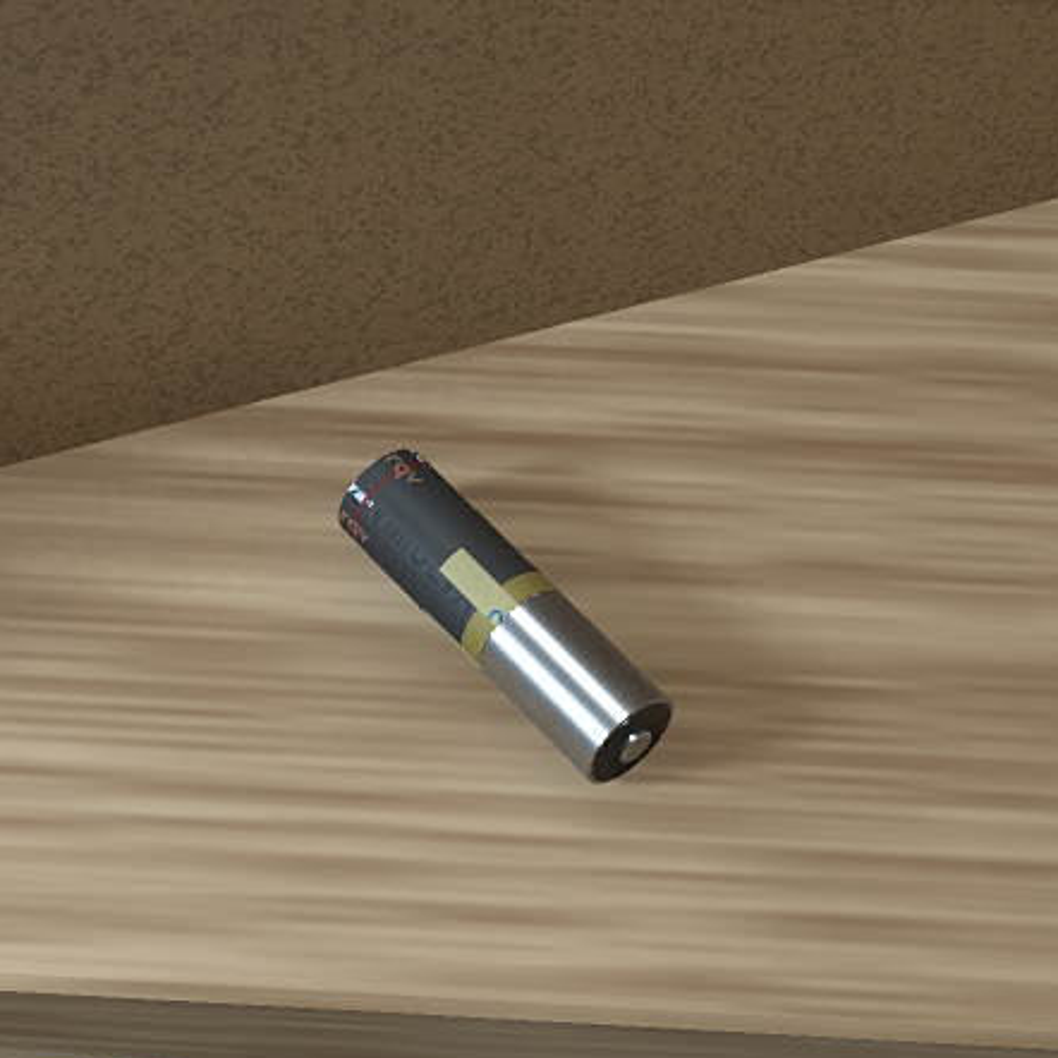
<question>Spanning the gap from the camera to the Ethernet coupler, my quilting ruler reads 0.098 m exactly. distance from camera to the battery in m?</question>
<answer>The distance from the camera to the battery is 0.396 m.</answer>
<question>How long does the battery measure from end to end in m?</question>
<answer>The true length of the battery, not its pixel size, is 0.068 m.</answer>
